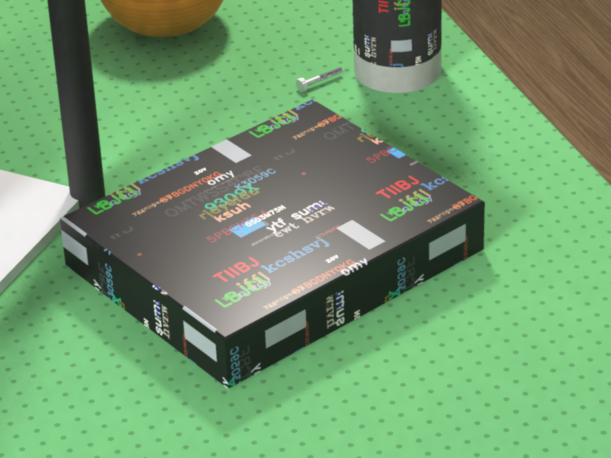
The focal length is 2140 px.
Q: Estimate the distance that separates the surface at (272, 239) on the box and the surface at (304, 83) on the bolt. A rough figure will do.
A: 7 inches
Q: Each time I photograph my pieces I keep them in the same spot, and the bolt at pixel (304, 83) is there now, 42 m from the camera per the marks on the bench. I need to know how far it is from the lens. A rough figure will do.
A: I think there's been a mix-up: it looks like 42 inches, not 42 m.
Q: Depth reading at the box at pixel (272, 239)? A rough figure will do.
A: 37 inches
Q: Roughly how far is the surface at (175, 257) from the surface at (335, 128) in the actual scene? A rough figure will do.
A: 5 inches
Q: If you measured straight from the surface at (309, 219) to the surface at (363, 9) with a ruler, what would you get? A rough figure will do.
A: 6 inches
